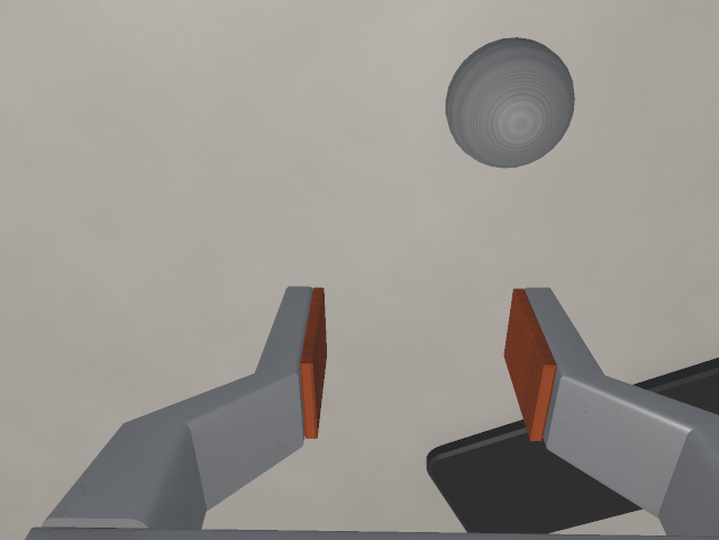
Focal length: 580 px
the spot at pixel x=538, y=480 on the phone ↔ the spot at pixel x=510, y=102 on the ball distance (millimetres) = 194
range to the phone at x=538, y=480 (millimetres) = 277
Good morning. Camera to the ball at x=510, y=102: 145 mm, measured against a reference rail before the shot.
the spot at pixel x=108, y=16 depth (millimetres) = 170
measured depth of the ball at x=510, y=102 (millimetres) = 145
